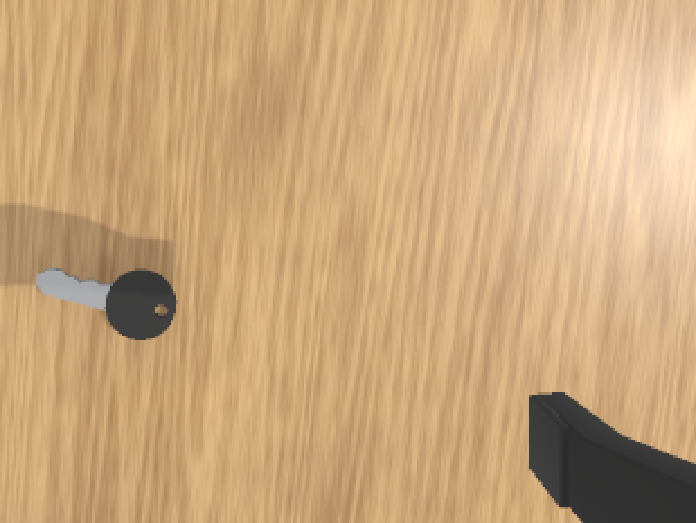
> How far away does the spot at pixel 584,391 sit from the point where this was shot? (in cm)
It's roughly 30.1cm from the lens.
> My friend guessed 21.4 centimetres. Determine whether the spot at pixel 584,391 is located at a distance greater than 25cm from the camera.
yes
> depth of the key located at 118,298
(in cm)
I'd estimate 26.8cm.
